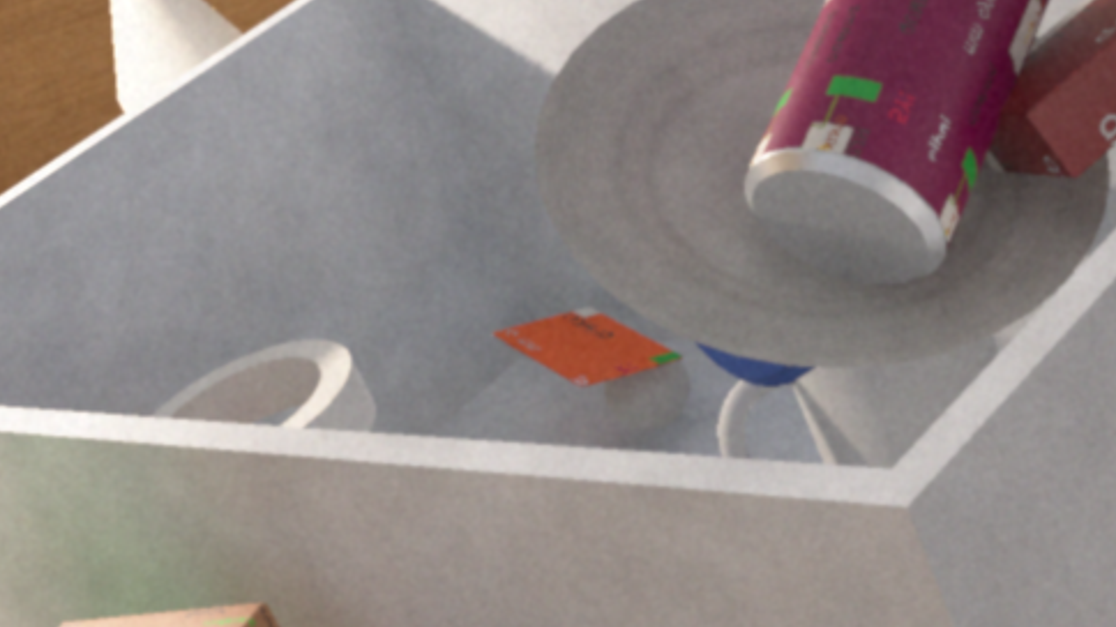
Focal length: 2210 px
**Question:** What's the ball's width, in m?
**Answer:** About 0.037 m.

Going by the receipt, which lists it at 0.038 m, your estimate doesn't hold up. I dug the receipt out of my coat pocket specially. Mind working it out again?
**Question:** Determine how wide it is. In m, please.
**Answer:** 0.038 m wide.

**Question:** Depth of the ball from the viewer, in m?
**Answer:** It's 1.035 m away.

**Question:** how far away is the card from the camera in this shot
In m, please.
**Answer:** The camera is 1.049 m from the card.

